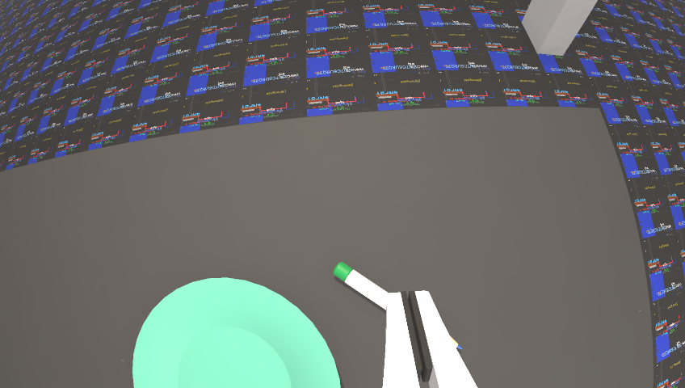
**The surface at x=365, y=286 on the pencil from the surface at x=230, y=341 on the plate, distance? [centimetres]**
Around 9.9cm.

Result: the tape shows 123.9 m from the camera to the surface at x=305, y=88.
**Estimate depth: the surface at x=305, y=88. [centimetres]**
I think there's been a mix-up: it looks like 123.9cm, not 123.9 m.

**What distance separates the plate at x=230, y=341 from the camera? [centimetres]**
Around 20.6cm.

